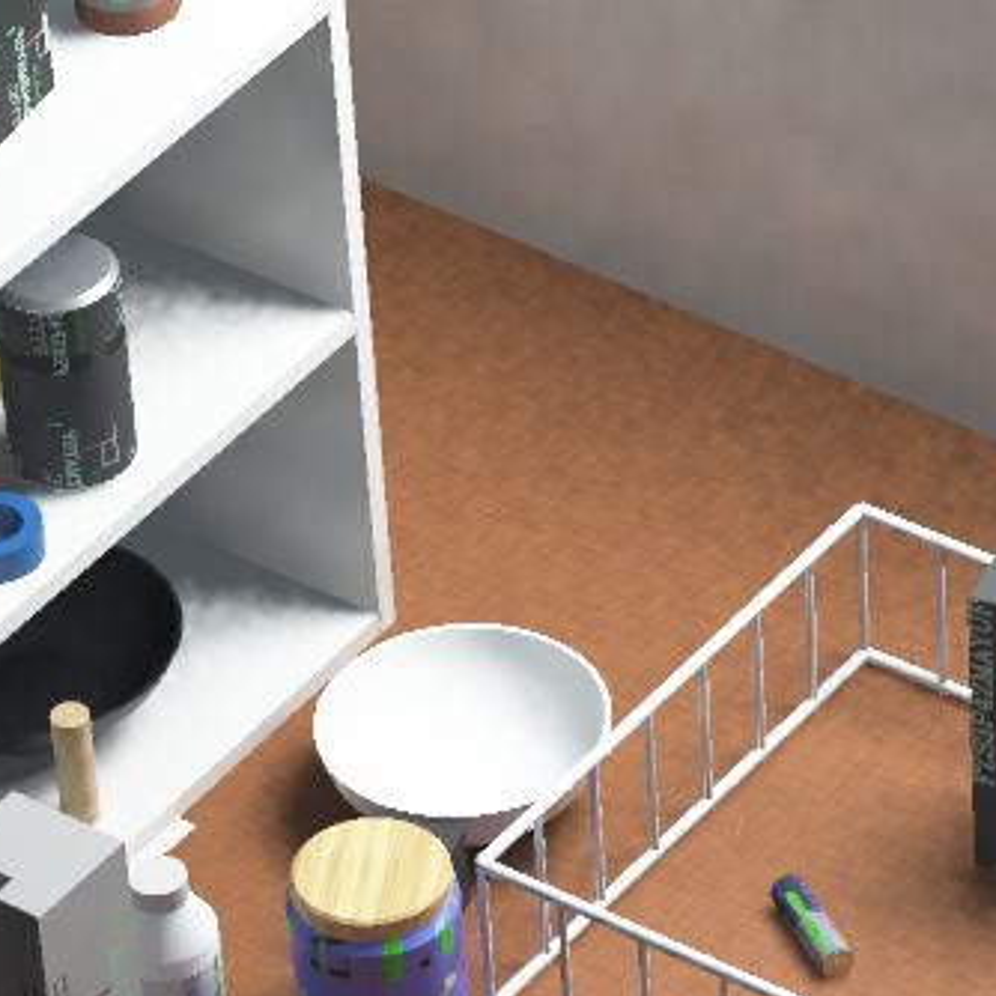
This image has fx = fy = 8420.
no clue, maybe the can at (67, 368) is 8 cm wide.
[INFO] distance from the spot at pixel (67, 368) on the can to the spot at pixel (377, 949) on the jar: 33 cm
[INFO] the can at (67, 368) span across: 6 cm
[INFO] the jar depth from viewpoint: 421 cm
